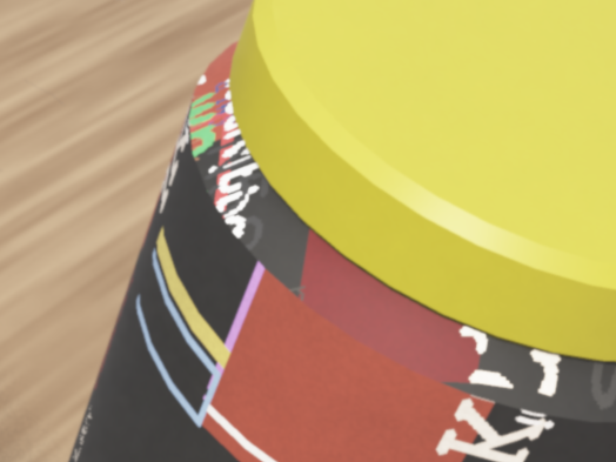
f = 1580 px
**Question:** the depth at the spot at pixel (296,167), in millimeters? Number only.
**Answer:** 193

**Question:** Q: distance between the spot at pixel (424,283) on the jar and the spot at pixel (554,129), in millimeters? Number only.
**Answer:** 31

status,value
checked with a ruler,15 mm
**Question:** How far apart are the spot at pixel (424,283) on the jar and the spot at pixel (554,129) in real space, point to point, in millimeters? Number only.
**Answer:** 15

